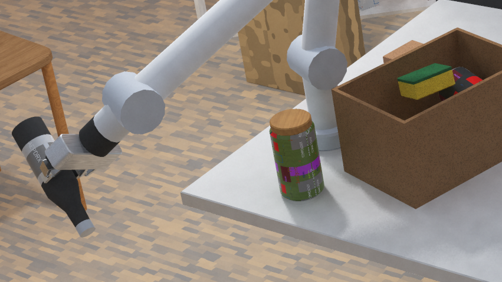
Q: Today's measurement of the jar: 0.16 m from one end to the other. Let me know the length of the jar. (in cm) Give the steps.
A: Physical span ≈ 16.0 cm (given)
No estimate is needed, so the answer is 16.0 cm.
